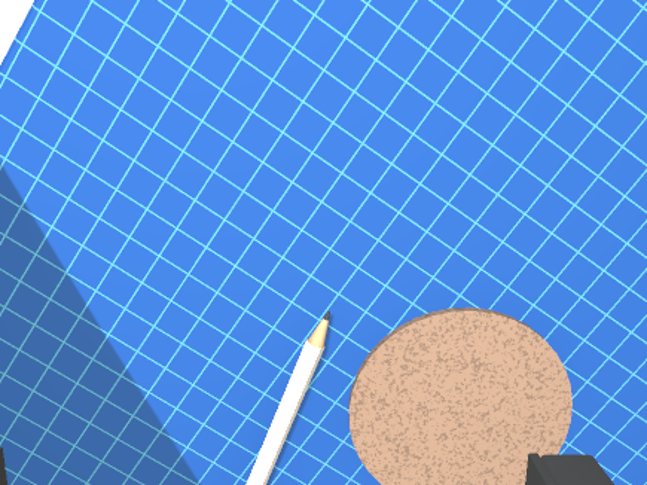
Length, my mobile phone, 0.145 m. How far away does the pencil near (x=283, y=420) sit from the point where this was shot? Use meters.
0.255
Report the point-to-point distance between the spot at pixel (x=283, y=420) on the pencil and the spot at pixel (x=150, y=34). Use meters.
0.161
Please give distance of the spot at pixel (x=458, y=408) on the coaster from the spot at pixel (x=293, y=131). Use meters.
0.134
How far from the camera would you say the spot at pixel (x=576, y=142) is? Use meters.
0.235
